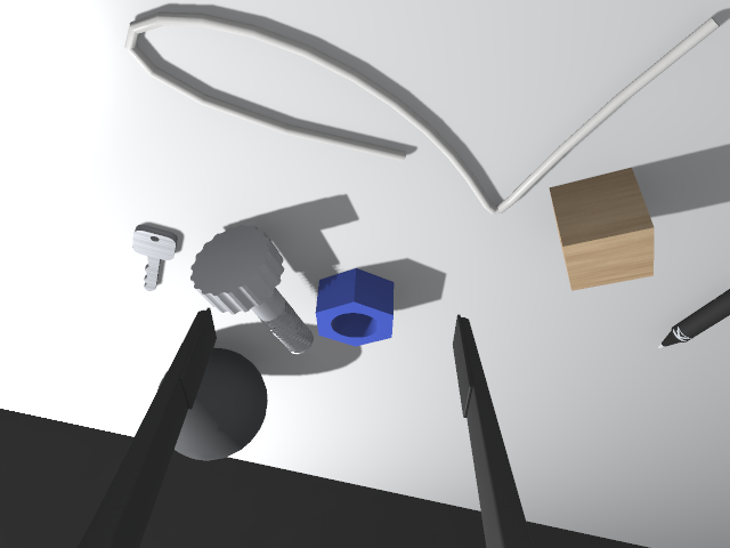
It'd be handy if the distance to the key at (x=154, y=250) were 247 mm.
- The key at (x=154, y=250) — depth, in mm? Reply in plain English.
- Somewhere near 253 mm.
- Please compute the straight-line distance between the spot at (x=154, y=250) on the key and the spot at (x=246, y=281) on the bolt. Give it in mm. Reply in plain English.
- Roughly 64 mm.
